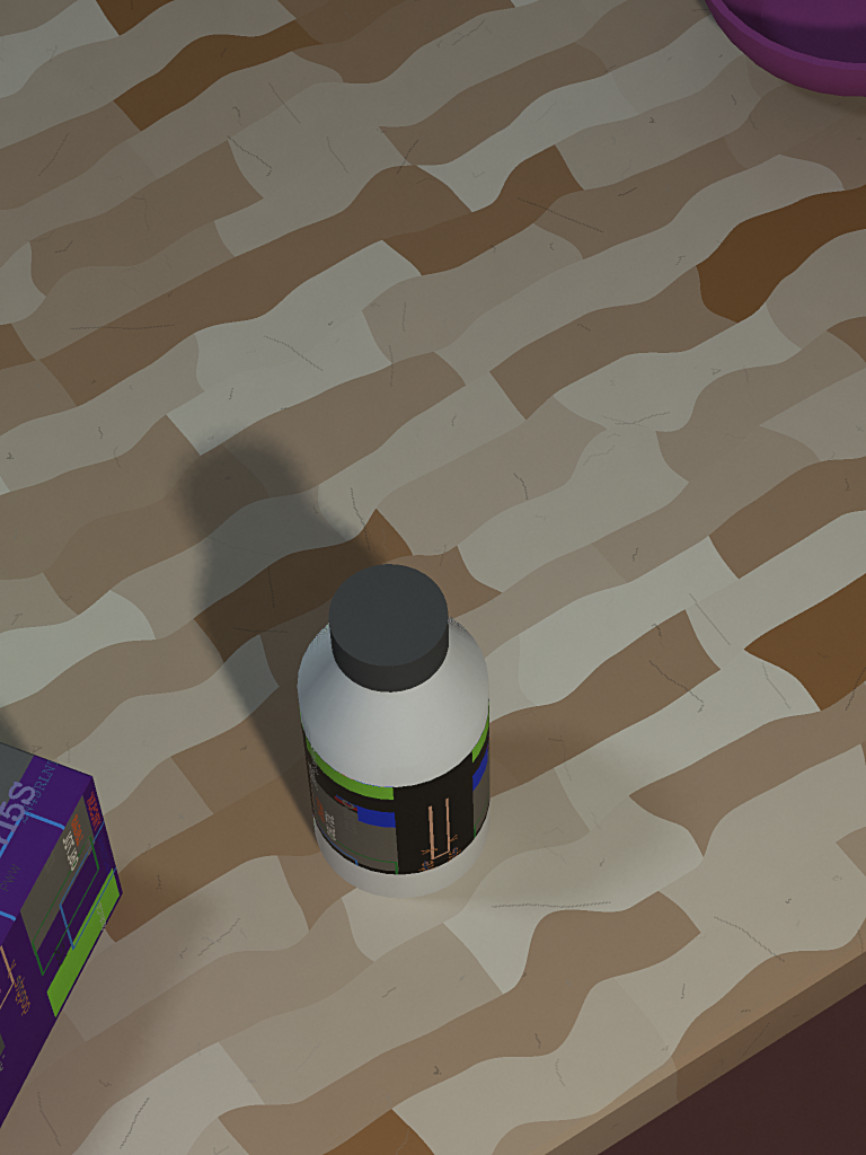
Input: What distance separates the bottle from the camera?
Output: About 29 inches.
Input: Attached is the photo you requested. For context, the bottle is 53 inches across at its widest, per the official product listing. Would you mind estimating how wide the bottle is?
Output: That 53 inches doesn't fit this picture. I'd estimate 1.9 inches.
